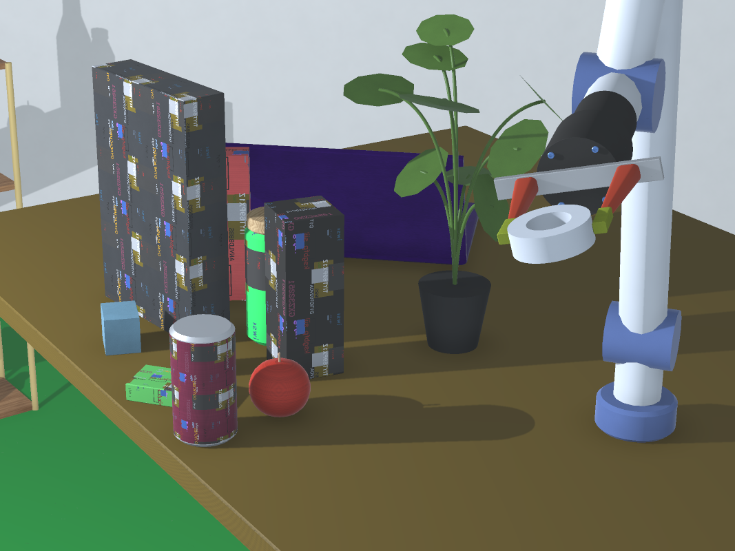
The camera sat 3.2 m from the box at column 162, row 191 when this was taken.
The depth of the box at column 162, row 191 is 3.2 m.
